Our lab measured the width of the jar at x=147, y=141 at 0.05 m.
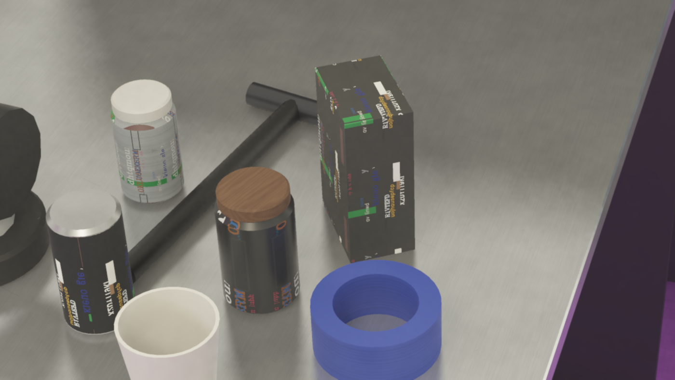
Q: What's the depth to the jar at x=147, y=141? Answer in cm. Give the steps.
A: Real span ~ 5.0 cm (from the question)
Edge pixels: (115, 146), (178, 137)
Apparent span = sqrt((178 - 115)**2 + (146 - 137)**2) = 64 px
Focal length ~ 1620 px
Distance from the camera = focal length * real span / apparent span = 1620 * 5.0 / 64 = 126.6 cm
